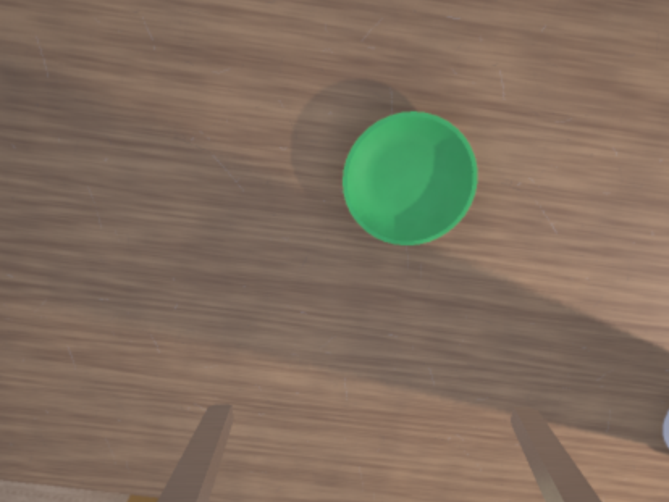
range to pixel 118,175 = 0.32 meters
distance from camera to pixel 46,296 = 0.35 meters
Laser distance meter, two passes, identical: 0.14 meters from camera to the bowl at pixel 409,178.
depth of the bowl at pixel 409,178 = 0.14 meters
